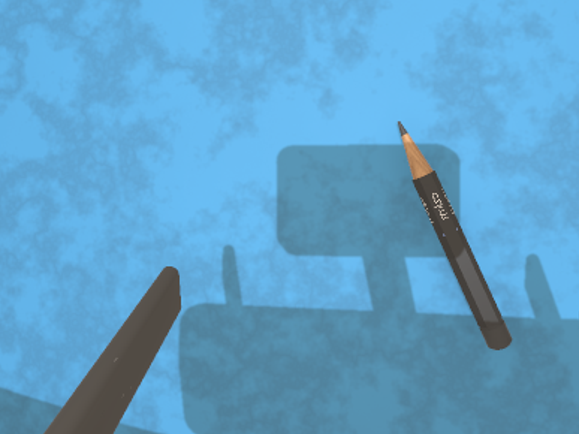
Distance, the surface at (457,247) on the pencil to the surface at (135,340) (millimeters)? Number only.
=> 112
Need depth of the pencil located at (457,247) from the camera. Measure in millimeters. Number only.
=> 160
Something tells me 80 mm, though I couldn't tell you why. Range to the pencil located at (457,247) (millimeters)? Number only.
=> 160
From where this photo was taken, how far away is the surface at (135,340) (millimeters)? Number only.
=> 98
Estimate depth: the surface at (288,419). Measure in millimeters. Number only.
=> 189
